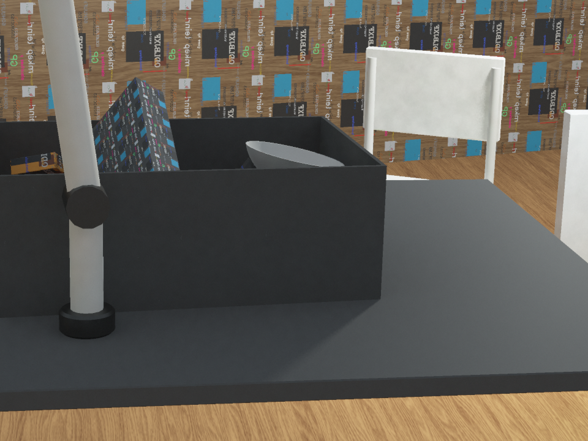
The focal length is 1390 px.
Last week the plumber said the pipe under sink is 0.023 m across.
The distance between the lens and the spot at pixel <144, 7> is 5.79 m.
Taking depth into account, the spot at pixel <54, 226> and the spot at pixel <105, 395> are 0.34 m apart.
